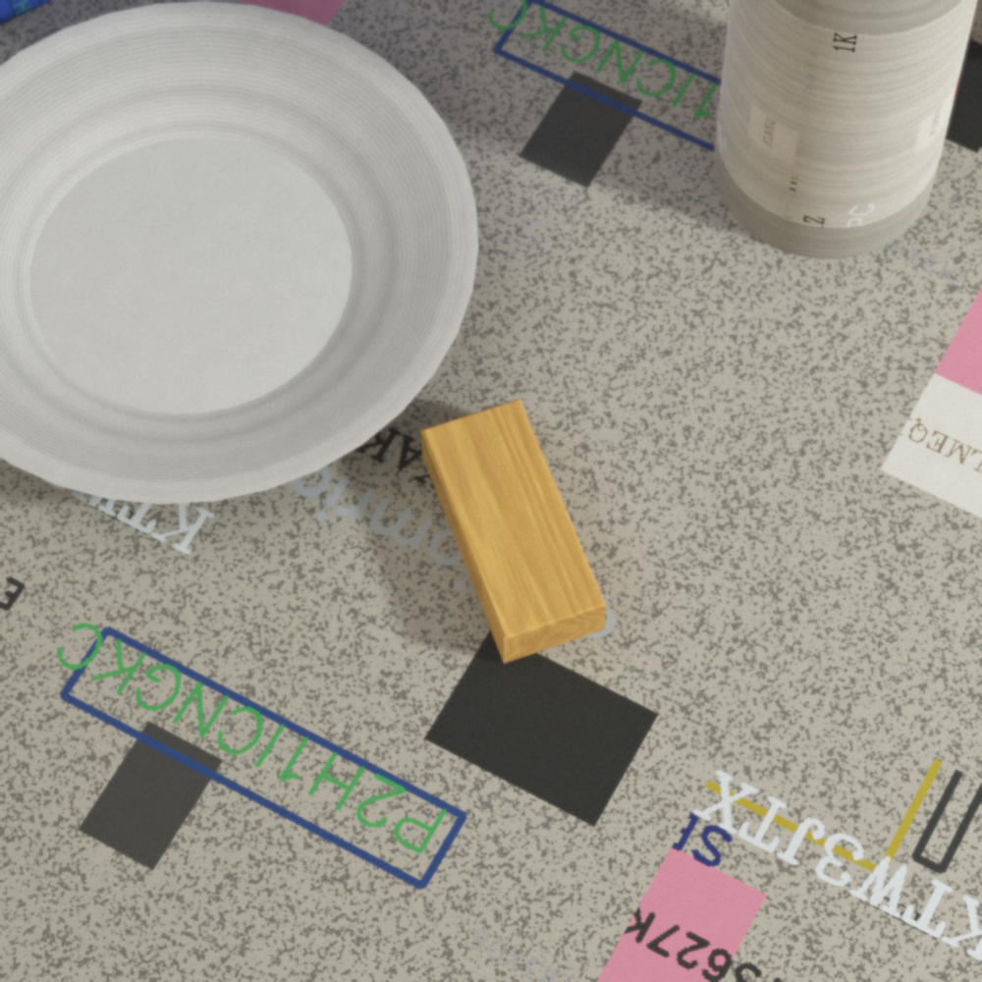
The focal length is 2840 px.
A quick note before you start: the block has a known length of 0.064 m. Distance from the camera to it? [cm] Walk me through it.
Real size ≈ 6.4 cm (given)
Edges: (468, 415), (558, 644)
Size in pixels = √((558 - 468)² + (644 - 415)²) = 246 px
Distance = focal length · real size / size in pixels = 2840 · 6.4 / 246 = 73.9 cm
